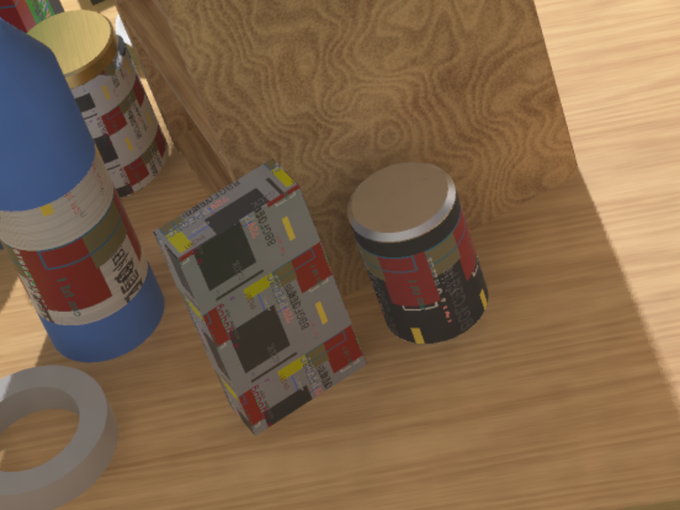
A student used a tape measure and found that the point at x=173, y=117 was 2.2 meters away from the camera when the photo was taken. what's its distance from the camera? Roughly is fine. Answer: I'll go with the given 2.2 meters.
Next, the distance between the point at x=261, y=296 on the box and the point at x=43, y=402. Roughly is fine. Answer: 0.3 meters
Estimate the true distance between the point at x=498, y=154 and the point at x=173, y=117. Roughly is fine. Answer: Straight line: 0.3 meters.
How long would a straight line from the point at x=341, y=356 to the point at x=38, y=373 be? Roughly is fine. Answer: It comes to 0.3 meters.
